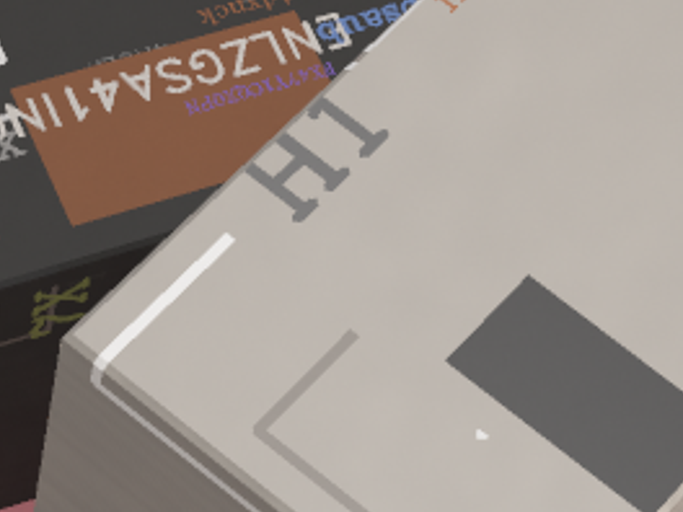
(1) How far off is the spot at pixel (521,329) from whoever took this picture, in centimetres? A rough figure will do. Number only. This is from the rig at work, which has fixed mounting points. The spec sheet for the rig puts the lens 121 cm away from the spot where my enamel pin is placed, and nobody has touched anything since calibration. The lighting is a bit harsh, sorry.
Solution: 38
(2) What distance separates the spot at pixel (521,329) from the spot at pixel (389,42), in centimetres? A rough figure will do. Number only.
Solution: 4
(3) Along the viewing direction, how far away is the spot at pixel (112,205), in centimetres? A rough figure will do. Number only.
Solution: 52
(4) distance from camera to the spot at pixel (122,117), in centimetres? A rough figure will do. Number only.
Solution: 53
